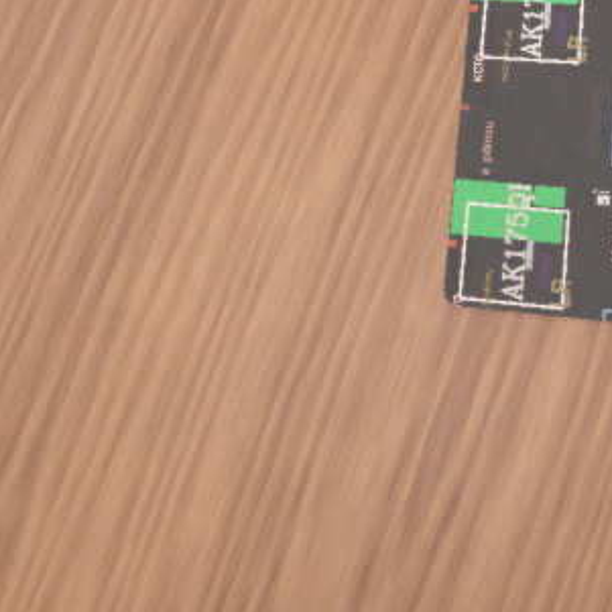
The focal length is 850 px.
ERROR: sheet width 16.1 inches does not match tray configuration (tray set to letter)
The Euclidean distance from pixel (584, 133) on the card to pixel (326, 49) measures 2.5 inches.
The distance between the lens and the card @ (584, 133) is 7.2 inches.
